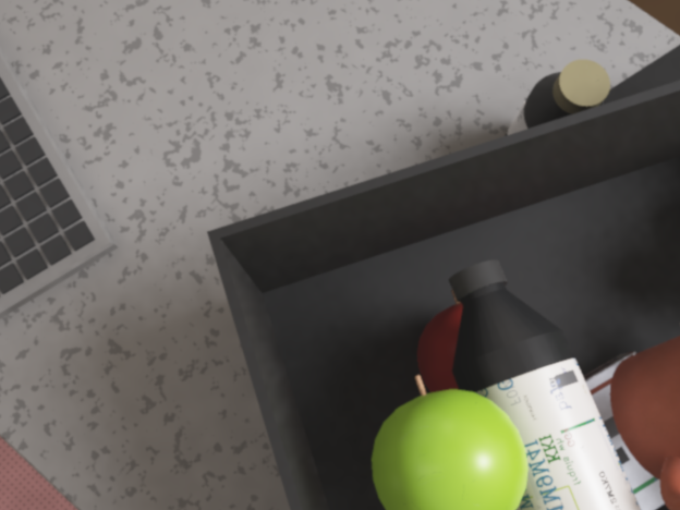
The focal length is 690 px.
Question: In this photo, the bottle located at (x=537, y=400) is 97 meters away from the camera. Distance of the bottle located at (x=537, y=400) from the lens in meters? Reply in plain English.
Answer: It looks closer to 0.33 meters, so I'd double-check that 97 meters.

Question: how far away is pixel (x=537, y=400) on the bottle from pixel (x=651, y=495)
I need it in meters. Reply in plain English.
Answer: Estimated: 0.16 meters.

